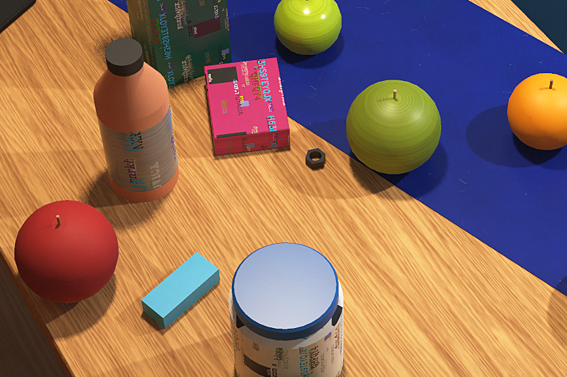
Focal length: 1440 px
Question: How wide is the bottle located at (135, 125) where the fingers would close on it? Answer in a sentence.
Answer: In reality, the bottle located at (135, 125) is 2.4 inches wide.

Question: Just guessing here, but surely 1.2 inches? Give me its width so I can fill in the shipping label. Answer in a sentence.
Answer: The physical width of the bottle located at (135, 125) comes out to 2.4 inches.

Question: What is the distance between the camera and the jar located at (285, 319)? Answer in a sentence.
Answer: The jar located at (285, 319) is at a depth of 41.3 inches.

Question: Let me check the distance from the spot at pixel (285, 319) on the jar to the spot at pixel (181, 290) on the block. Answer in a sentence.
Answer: The distance from the spot at pixel (285, 319) on the jar to the spot at pixel (181, 290) on the block is 6.2 inches.

